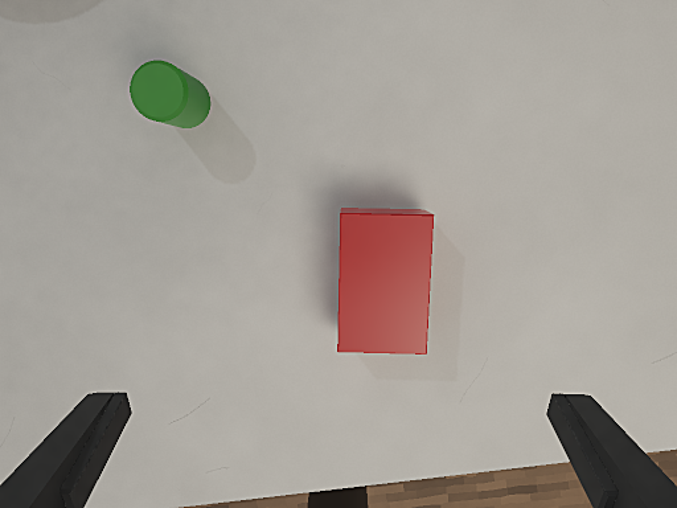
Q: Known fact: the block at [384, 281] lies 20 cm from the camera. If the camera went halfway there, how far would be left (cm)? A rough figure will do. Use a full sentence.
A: It works out to 10 cm.
